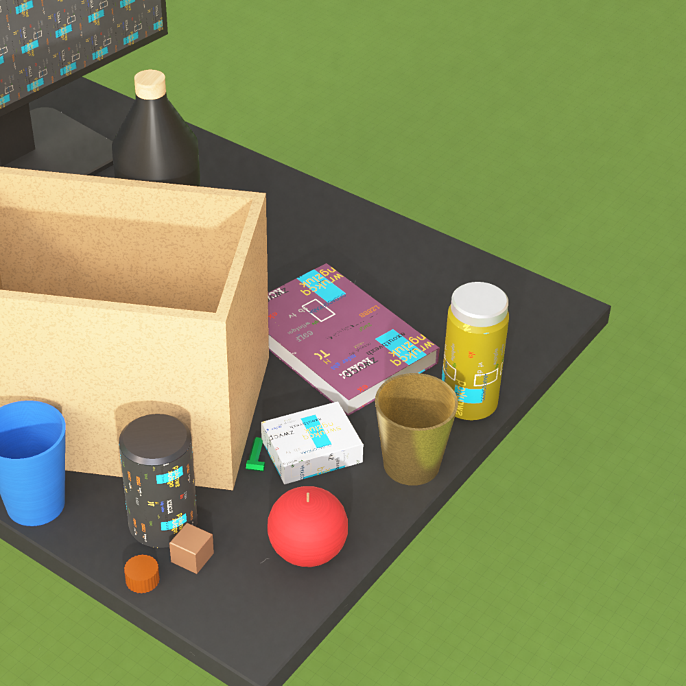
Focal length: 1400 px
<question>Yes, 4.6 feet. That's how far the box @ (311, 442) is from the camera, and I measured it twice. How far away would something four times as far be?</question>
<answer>18.4 feet</answer>
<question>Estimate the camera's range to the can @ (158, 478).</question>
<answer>4.1 feet</answer>
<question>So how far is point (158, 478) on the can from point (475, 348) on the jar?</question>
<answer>1.1 feet</answer>
